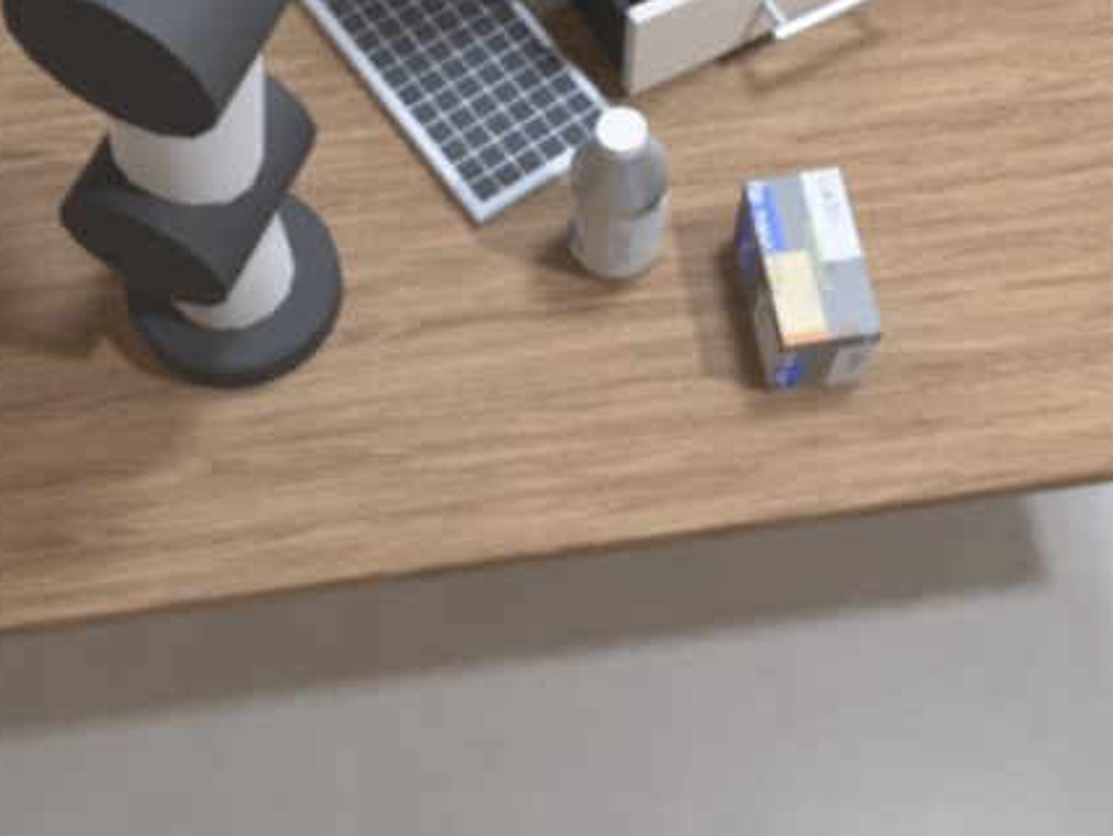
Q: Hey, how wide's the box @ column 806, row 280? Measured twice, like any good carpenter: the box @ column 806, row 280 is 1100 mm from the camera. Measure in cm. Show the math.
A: Depth = 110.0 cm (given)
Endpoints: (749, 292), (864, 265)
Size in pixels = √((864 − 749)² + (292 − 265)²) = 118 px
Focal length ≈ 1630 px
Real size = depth × size in pixels / focal length = 110.0 × 118 / 1630 = 8.0 cm
